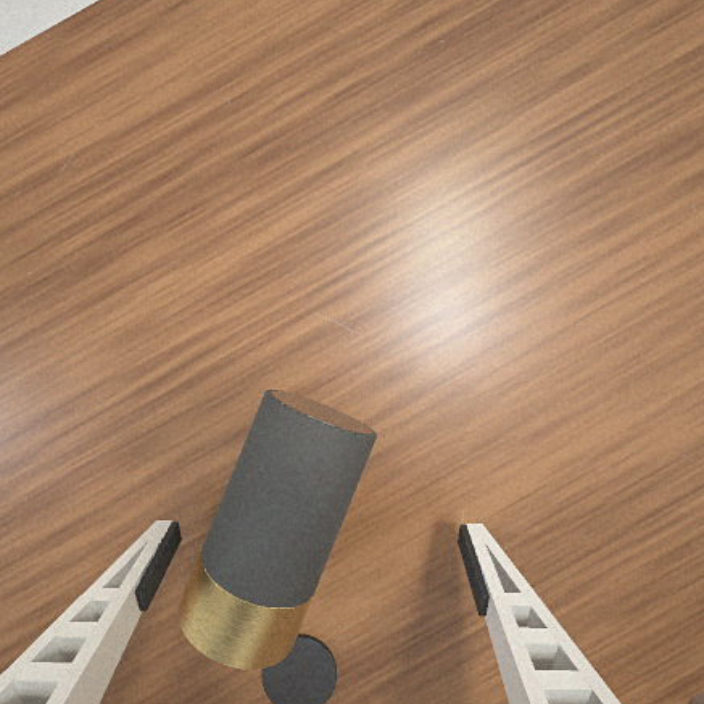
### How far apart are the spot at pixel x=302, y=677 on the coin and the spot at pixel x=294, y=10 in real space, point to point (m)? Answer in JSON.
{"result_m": 0.211}

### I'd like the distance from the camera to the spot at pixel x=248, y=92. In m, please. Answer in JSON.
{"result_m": 0.13}

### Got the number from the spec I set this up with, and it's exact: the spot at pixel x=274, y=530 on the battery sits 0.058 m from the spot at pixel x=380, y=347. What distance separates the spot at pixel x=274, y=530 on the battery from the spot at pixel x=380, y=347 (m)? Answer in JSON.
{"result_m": 0.058}

